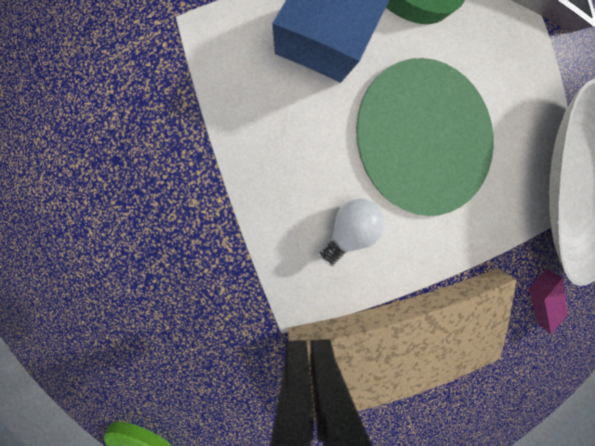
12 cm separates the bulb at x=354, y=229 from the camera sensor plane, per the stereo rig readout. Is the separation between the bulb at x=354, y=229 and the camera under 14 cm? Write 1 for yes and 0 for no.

1

